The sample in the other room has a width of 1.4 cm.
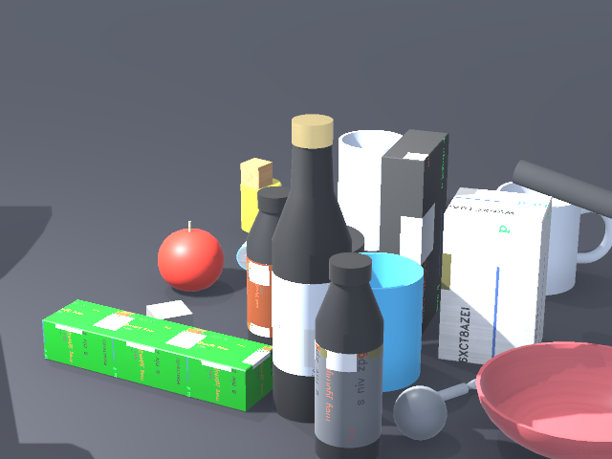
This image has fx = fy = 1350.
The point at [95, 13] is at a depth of 244 cm.
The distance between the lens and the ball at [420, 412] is 98.4 cm.
